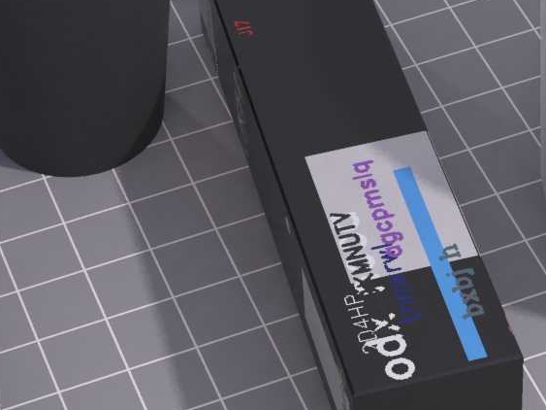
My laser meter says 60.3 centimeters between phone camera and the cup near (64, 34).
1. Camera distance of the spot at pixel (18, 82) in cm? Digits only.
62
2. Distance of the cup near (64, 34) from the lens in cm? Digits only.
60.3
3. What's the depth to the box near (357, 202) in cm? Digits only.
59
